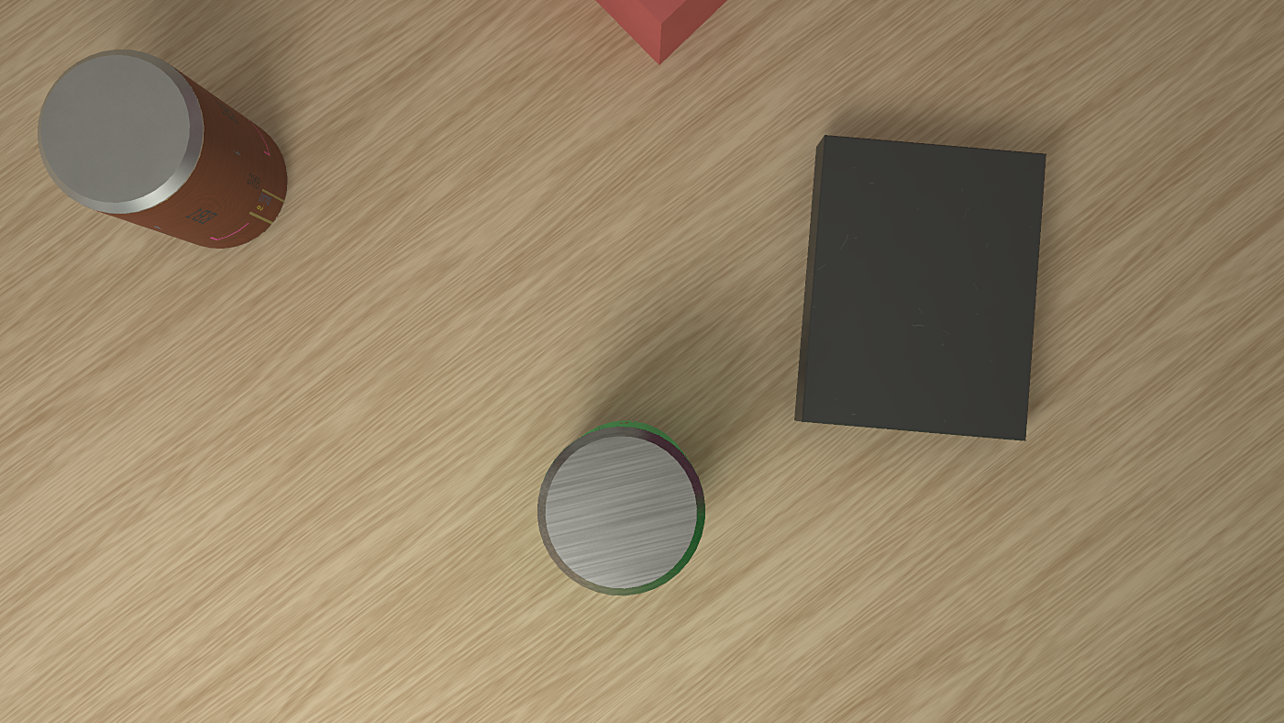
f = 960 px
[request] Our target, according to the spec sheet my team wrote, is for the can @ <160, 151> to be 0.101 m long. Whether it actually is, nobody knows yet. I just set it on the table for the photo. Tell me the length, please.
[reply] 0.122 m
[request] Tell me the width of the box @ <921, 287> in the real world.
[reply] 0.121 m
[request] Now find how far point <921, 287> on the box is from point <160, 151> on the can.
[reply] 0.373 m
